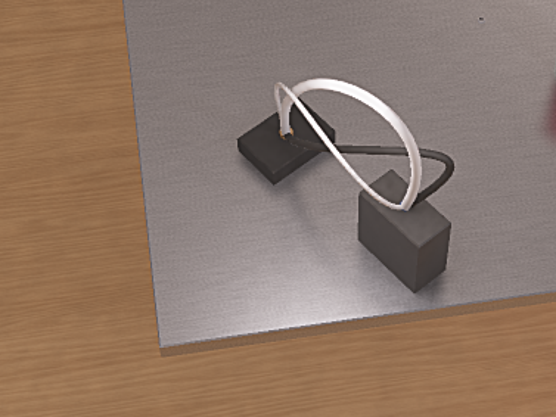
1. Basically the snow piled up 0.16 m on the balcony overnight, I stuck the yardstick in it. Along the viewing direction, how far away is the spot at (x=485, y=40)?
Maybe 2.04 m.
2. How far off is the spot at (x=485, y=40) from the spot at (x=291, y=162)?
0.37 m
